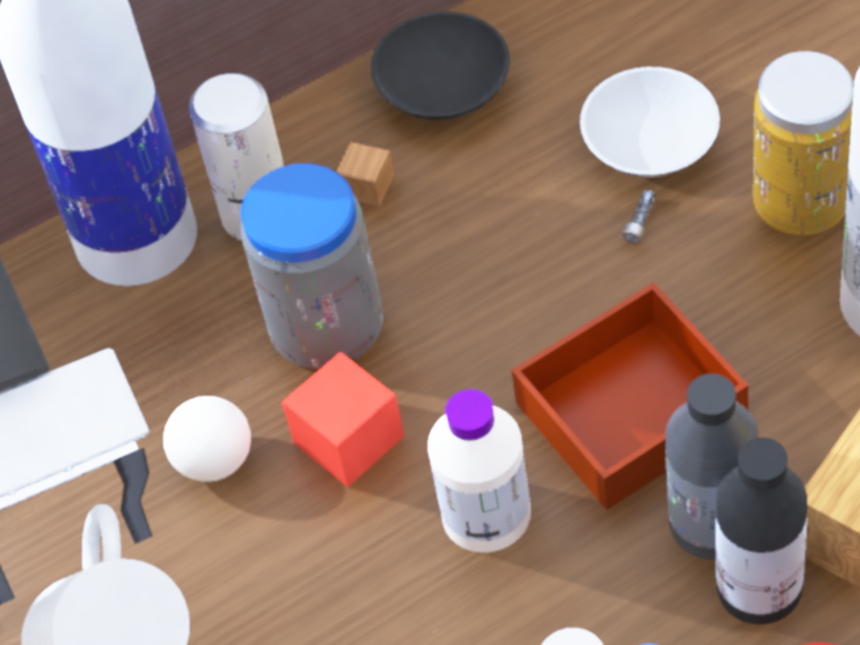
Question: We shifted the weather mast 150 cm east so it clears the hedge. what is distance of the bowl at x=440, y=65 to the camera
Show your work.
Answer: Real size ≈ 10.5 cm
Edges: (370, 66), (508, 66)
Size in pixels = 508 − 370 = 138 px
Focal length ≈ 2290 px
Distance from the camera = focal length × real size ÷ size in pixels = 2290 × 10.5 ÷ 138 = 174.2 cm
